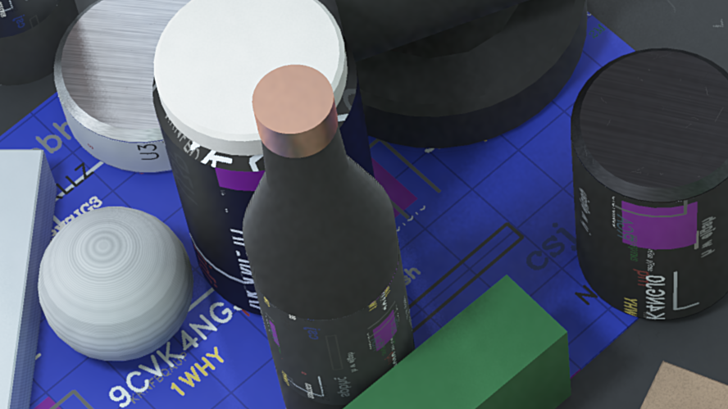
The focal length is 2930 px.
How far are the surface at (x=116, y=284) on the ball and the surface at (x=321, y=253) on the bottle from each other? Roughly 14.1 centimetres in a straight line.
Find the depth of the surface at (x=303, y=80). Depth: 107.2 centimetres.
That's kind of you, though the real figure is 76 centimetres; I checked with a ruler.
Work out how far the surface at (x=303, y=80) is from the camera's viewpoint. I'll go with the given 76 centimetres.
